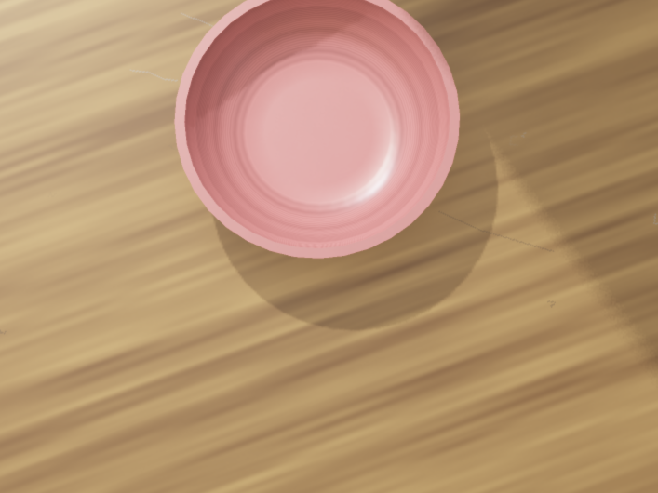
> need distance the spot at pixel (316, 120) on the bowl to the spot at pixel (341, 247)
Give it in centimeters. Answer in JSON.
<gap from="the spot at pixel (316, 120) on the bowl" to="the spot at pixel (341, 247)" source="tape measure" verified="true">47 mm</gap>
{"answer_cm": 4.7}
